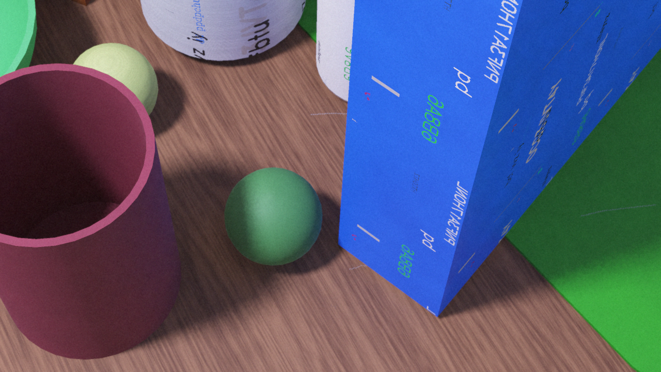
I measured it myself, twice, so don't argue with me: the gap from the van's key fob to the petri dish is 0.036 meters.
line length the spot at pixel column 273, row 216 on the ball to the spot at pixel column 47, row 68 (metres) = 0.106
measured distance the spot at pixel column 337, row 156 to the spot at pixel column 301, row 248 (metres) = 0.064
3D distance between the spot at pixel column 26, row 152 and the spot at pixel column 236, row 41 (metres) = 0.117
